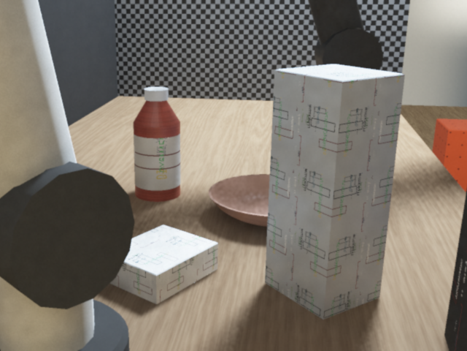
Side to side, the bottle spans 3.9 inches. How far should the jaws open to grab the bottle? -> 3.9 inches
